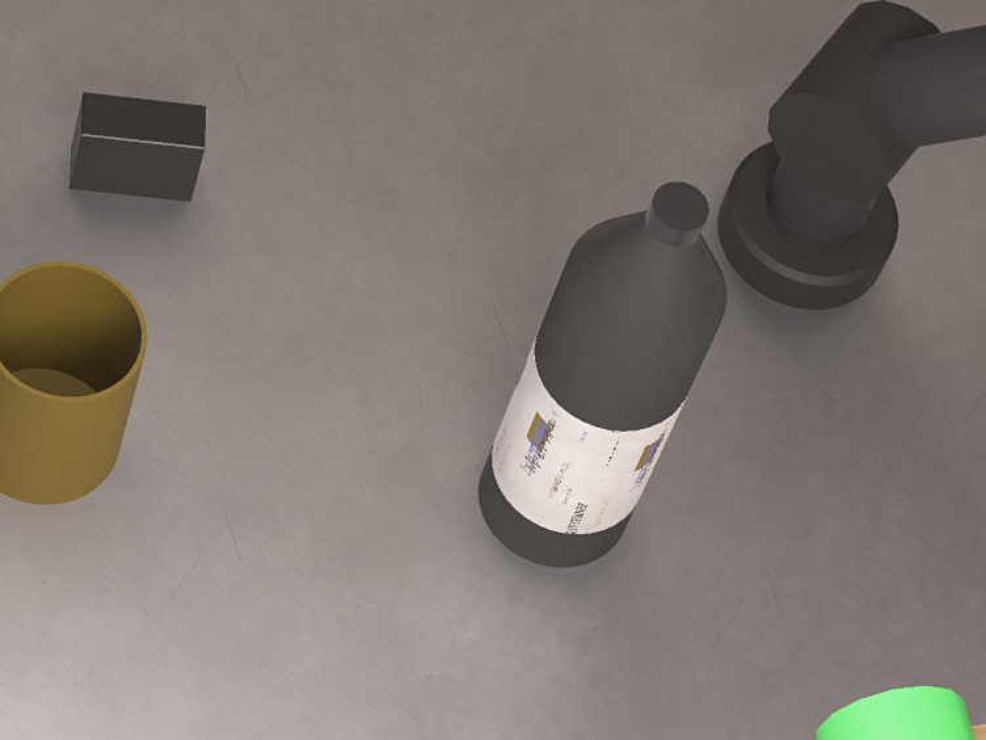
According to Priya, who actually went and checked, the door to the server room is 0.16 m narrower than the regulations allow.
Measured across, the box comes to 0.07 m.
